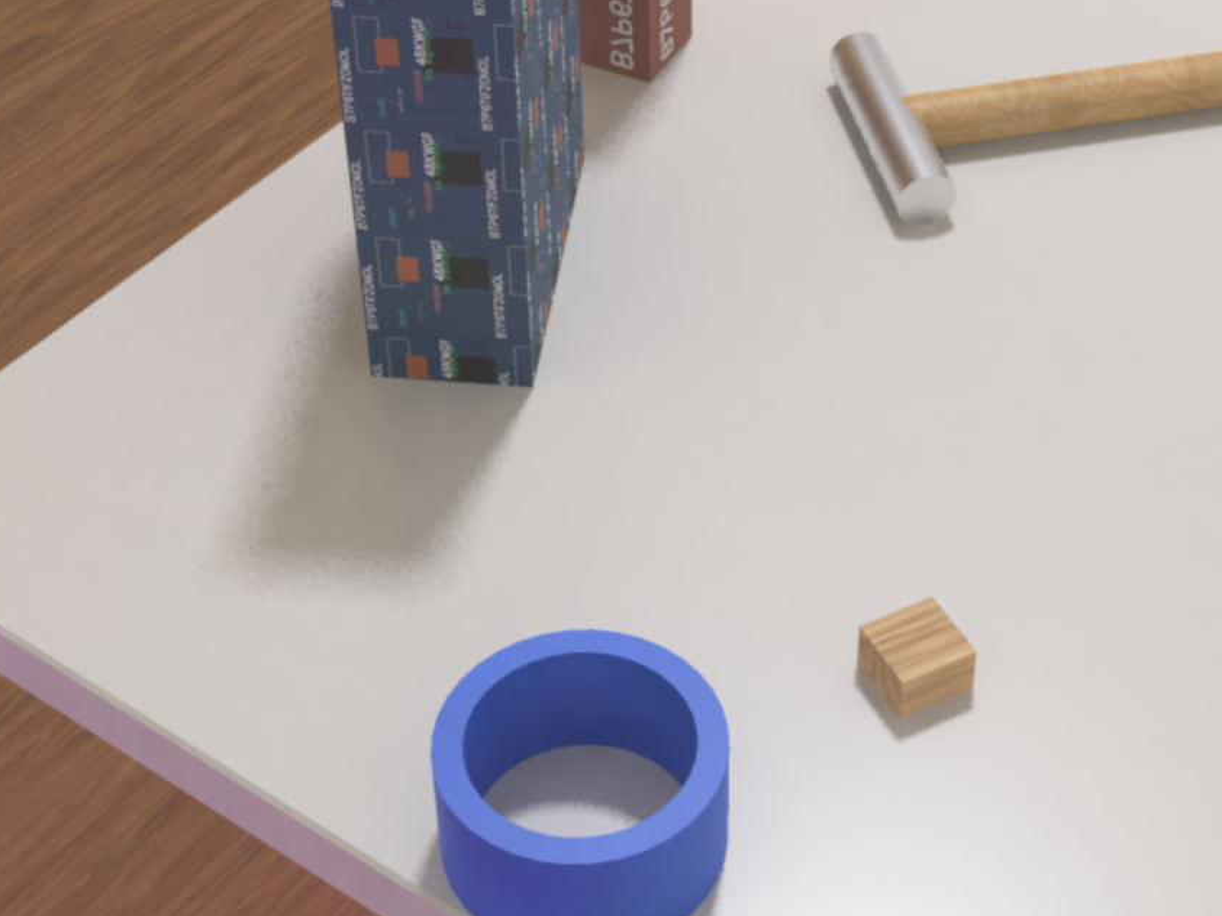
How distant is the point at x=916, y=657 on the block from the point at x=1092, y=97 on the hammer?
34.3 cm
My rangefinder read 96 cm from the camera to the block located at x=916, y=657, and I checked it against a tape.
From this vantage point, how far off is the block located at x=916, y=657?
96 cm
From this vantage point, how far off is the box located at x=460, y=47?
99.2 cm
